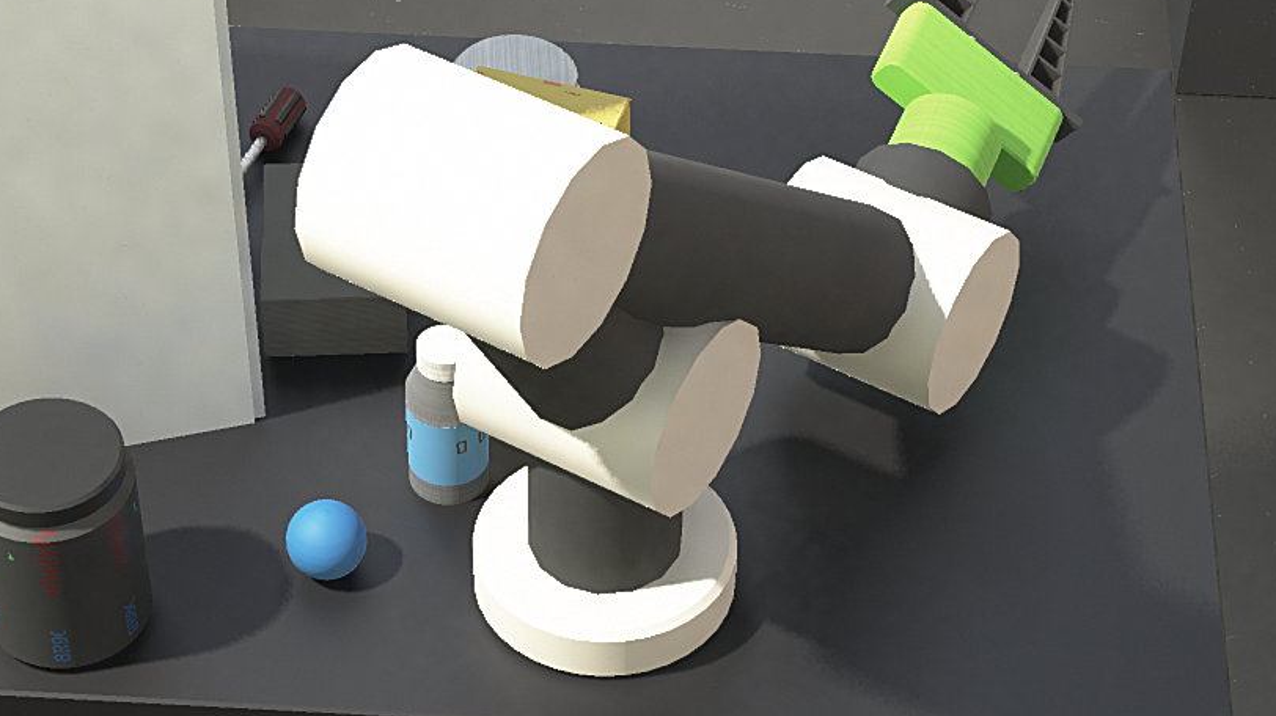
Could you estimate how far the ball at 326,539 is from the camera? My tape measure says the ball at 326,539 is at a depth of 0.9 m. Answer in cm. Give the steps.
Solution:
Depth ≈ 90.0 cm (as stated)
There's nothing to calculate: the depth is 90.0 cm.
